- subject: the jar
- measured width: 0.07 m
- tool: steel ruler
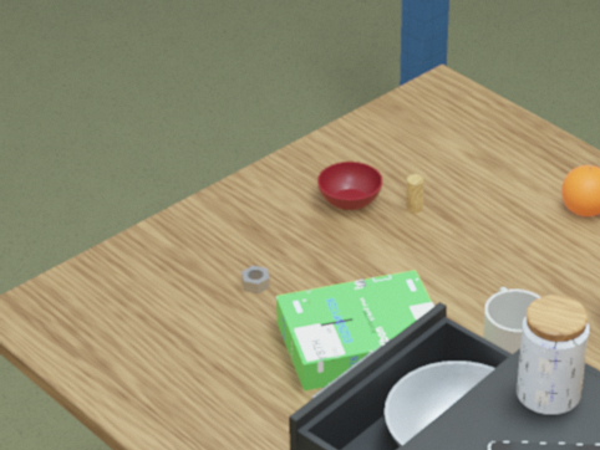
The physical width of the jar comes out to 0.07 m.
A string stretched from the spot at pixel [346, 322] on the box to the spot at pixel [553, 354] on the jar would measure 0.51 m.
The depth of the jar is 1.79 m.
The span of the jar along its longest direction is 0.14 m.
